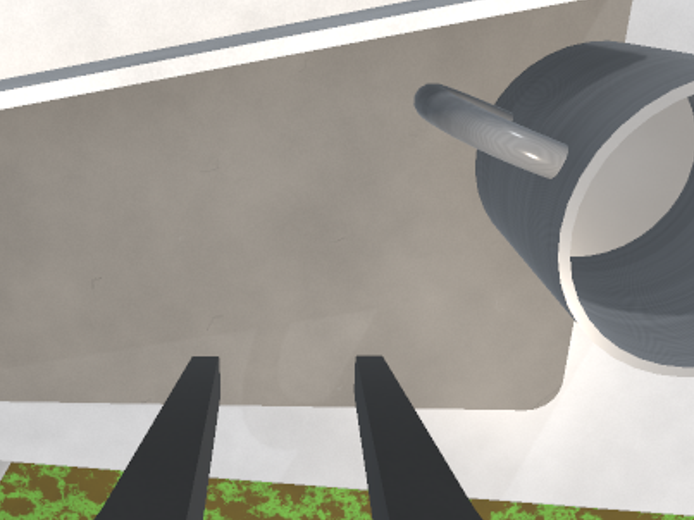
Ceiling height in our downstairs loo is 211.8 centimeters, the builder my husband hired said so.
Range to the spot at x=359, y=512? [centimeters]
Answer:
131.2
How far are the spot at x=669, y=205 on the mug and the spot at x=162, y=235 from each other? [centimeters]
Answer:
19
